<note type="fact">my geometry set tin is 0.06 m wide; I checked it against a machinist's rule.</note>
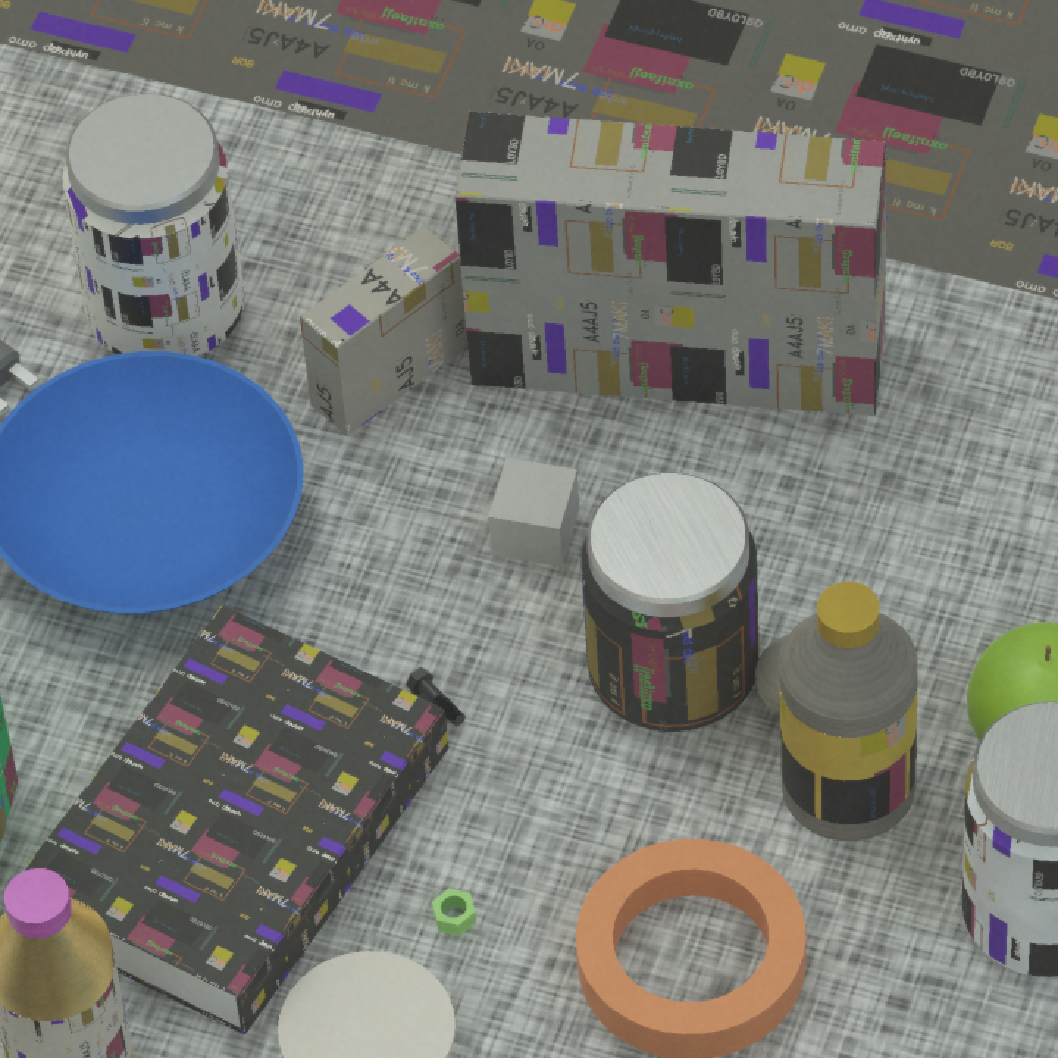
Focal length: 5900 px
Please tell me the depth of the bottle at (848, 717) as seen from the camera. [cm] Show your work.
Real size ≈ 6.5 cm
Edge pixels: (781, 711), (916, 711)
Size in pixels = 916 - 781 = 135 px
Distance = focal length · real size / size in pixels = 5900 · 6.5 / 135 = 284.1 cm
